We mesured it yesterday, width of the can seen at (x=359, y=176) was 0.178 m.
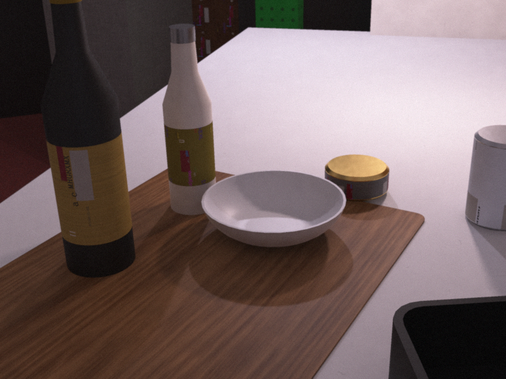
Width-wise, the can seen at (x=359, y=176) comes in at 0.178 m.
